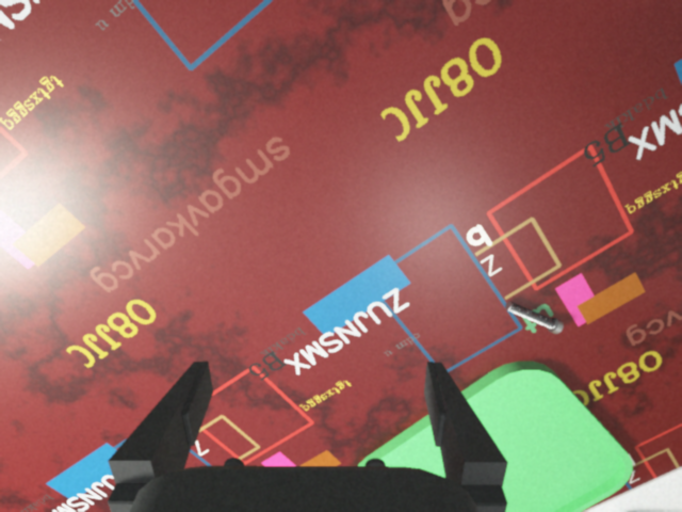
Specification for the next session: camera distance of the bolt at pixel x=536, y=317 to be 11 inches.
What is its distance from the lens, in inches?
14.8 inches
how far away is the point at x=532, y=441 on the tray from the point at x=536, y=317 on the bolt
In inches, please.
5.8 inches
